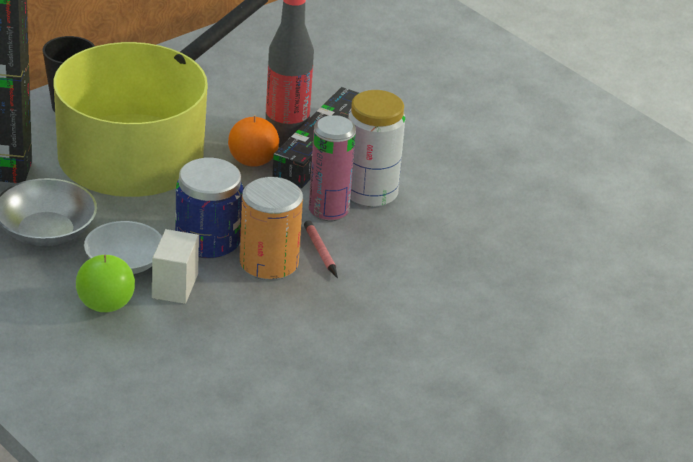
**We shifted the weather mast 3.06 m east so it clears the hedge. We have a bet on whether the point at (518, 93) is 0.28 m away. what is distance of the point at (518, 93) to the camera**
2.91 m

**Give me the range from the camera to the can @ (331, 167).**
2.58 m

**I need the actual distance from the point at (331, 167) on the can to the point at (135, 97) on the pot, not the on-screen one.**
0.35 m

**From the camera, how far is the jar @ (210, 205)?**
2.5 m

